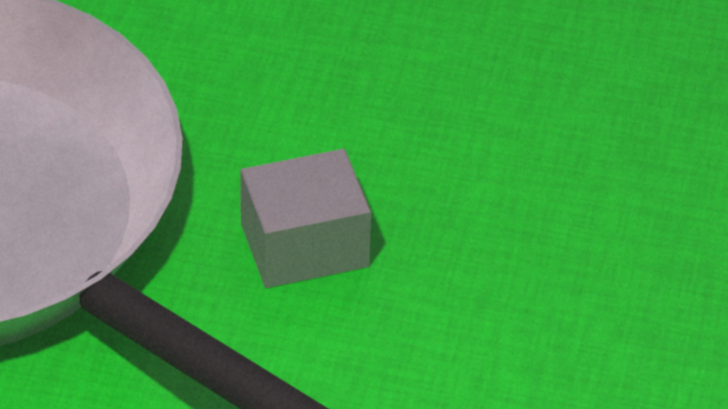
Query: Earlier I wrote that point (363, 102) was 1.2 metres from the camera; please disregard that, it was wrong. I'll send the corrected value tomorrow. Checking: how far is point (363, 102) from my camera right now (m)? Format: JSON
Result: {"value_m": 1.7}
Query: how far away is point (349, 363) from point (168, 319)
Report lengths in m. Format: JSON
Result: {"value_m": 0.1}
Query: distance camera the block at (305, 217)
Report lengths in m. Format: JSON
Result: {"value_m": 1.6}
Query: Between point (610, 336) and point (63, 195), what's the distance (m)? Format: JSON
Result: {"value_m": 0.3}
